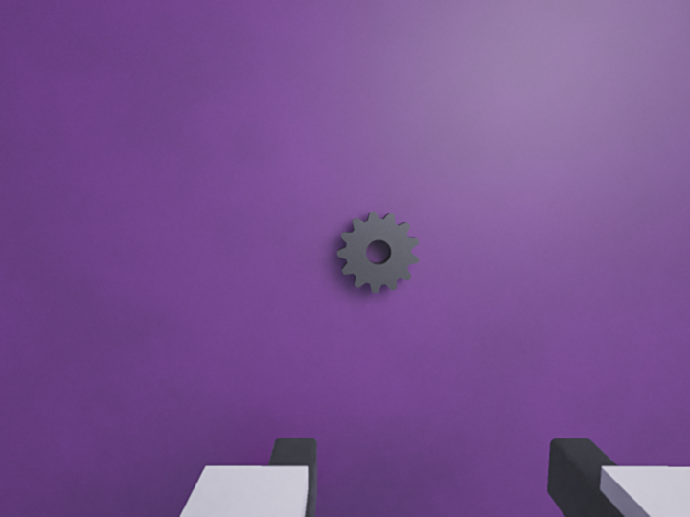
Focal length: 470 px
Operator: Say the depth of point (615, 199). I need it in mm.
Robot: 176 mm
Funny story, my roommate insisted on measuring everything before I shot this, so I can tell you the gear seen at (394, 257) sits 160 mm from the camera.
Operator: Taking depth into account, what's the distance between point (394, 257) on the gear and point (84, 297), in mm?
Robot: 112 mm
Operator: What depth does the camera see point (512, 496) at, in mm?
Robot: 177 mm
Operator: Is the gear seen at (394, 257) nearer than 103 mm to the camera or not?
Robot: no
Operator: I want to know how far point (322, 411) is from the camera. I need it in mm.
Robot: 175 mm
